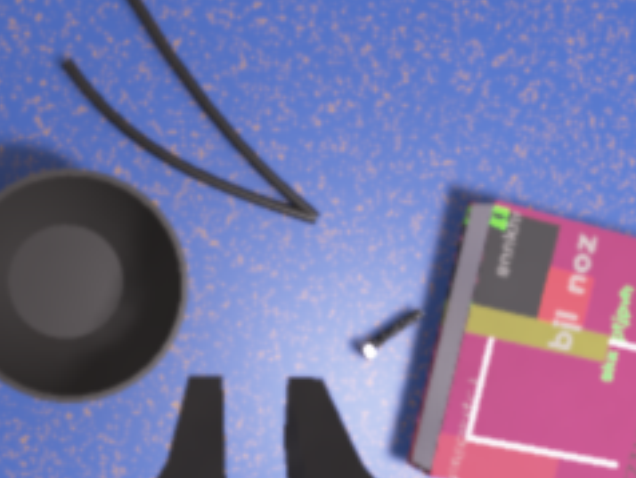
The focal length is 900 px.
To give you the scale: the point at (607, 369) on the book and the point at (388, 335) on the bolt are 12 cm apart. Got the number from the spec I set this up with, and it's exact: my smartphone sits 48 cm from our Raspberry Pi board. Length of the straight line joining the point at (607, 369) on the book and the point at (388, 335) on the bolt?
12 cm
